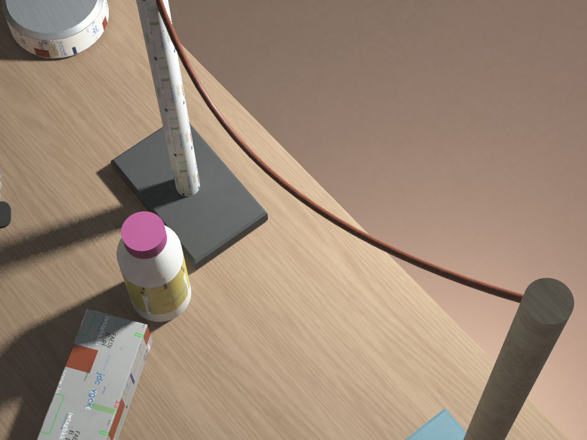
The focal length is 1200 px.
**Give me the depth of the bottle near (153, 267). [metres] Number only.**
0.832

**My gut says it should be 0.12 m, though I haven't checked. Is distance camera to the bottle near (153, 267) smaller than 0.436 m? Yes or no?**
No

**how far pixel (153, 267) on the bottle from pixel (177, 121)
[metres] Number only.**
0.103

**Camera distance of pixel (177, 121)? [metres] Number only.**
0.837

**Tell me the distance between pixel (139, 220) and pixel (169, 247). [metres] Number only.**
0.03

